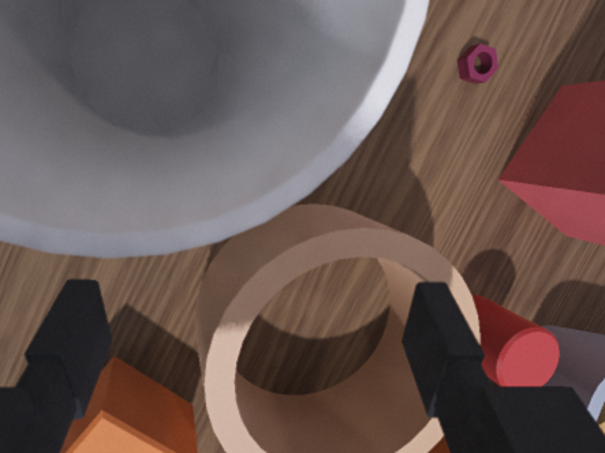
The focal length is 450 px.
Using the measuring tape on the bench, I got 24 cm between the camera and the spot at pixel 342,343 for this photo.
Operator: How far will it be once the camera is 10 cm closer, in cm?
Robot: 14 cm.
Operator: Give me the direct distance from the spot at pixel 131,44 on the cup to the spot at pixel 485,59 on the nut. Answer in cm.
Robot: 16.3 cm.
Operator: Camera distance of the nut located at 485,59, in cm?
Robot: 22.7 cm.
